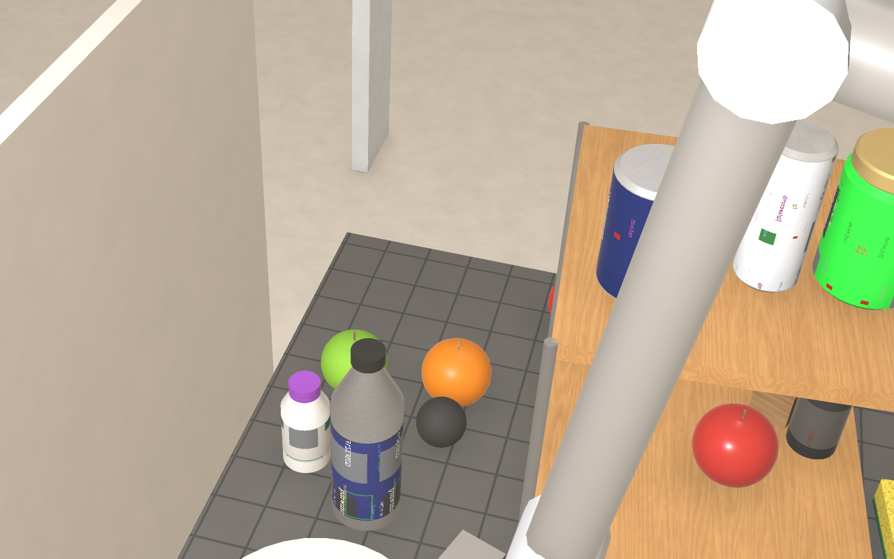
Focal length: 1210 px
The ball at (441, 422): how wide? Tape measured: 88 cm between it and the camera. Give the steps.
Depth = 88.0 cm, as given
Edge pixels: (416, 422), (466, 422)
Size in pixels = 466 - 416 = 50 px
True size = depth * size in pixels / focal length = 88.0 * 50 / 1210 = 3.6 cm
